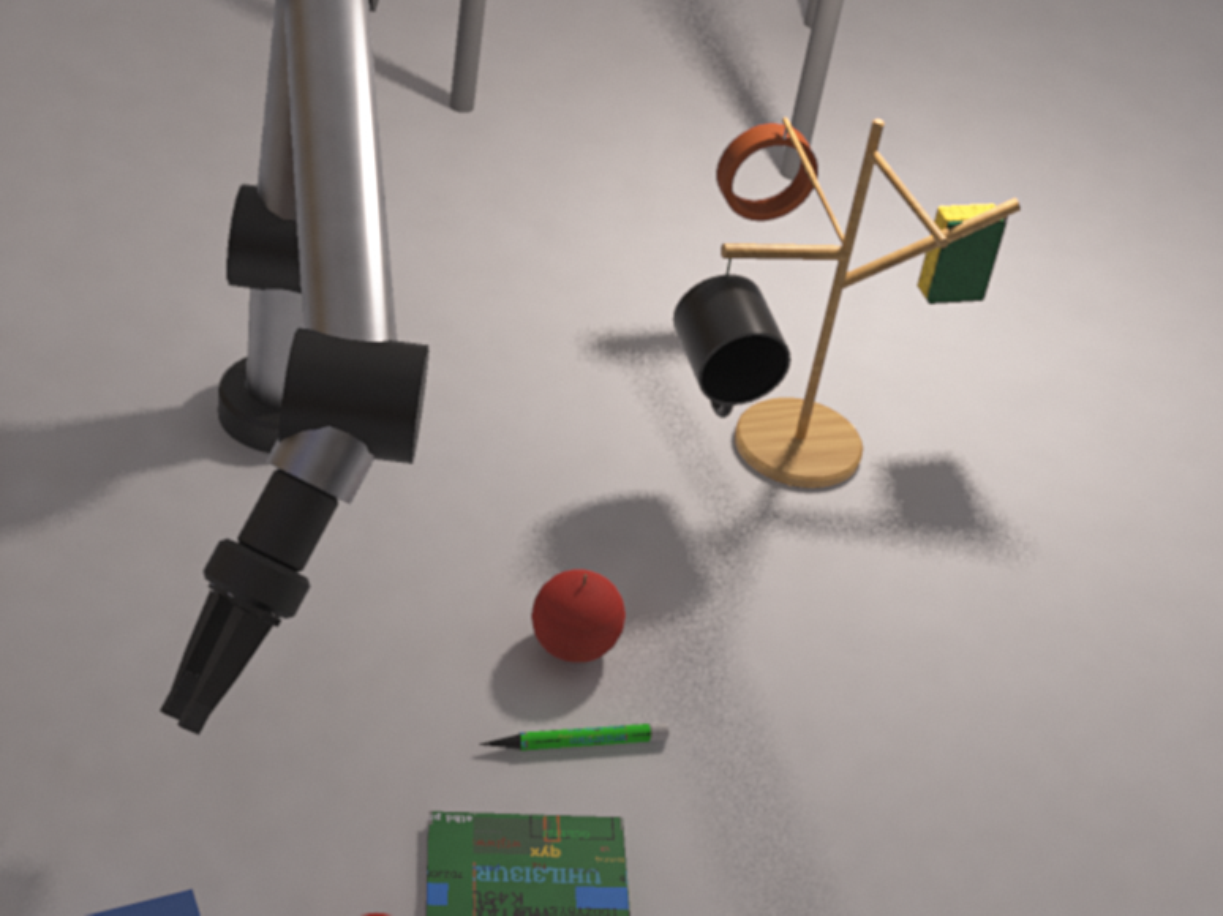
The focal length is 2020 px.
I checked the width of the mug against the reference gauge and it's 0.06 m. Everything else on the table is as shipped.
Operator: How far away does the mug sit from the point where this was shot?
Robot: 1.33 m
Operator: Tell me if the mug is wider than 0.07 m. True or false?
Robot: false
